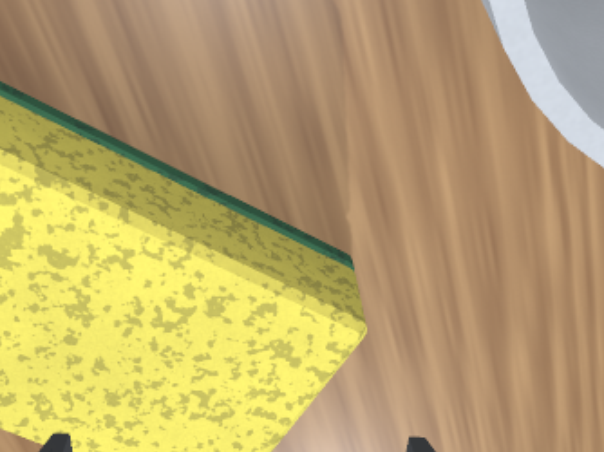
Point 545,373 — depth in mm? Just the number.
216
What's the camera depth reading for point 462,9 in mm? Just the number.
165
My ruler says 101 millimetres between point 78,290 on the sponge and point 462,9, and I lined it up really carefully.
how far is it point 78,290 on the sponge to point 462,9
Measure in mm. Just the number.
101
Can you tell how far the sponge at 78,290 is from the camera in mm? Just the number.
157
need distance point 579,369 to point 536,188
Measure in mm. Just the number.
61
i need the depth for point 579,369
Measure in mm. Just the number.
216
